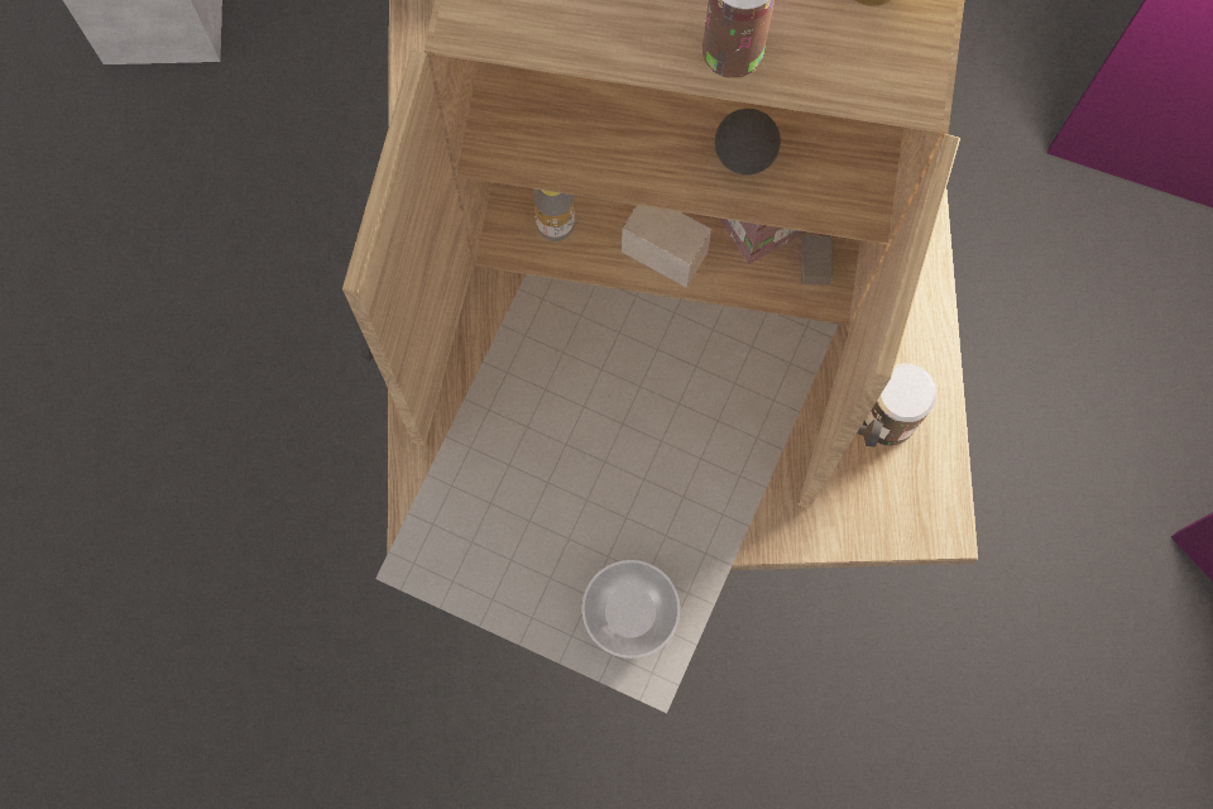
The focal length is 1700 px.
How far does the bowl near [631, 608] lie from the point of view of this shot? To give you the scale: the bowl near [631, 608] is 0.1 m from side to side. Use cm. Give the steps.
Real size ~ 10.0 cm (from the question)
Edges: (583, 609), (679, 609)
Size in pixels = 679 - 583 = 96 px
Distance = focal length * real size / size in pixels = 1700 * 10.0 / 96 = 177.1 cm
